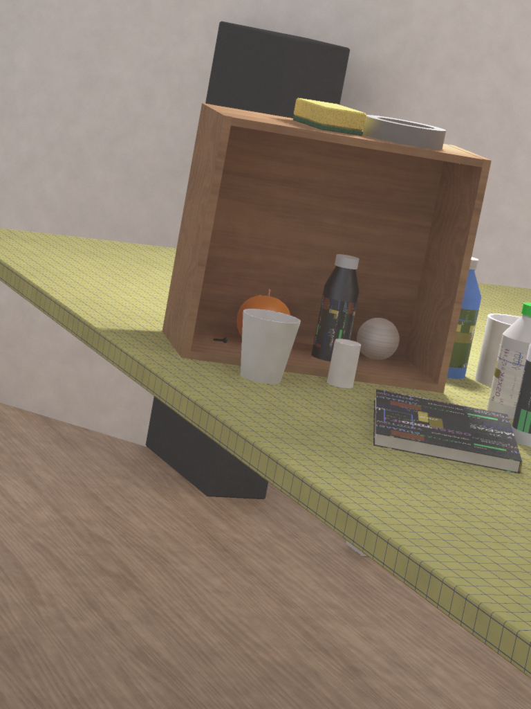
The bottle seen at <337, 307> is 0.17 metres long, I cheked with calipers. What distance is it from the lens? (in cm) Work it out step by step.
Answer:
Actual size = 17.0 cm (from the question)
Edges: (327, 361), (348, 255)
Apparent size = √((348 − 327)² + (361 − 255)²) = 108 px
Focal length ≈ 1870 px
Depth = focal length × actual size / apparent size = 1870 × 17.0 / 108 = 294.4 cm
